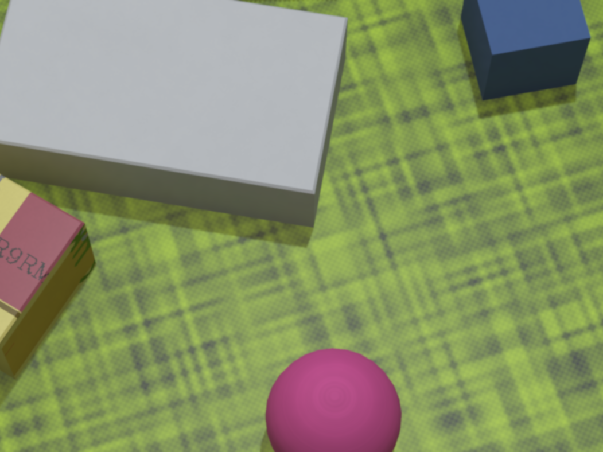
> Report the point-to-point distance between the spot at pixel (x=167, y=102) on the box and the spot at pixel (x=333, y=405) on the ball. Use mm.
117
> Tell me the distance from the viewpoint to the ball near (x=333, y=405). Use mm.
522
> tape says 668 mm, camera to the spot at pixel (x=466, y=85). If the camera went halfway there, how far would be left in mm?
334
